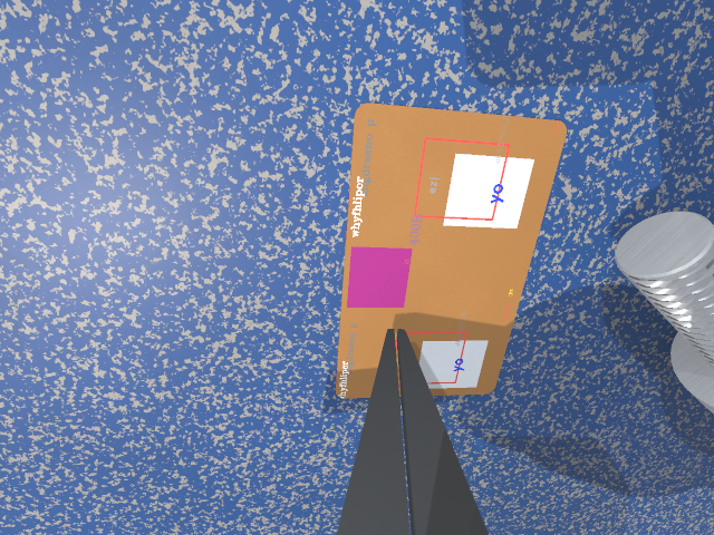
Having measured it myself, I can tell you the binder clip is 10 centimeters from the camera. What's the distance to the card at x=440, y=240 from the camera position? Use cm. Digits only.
9.7
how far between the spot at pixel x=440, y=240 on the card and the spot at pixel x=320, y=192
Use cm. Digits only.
3.4
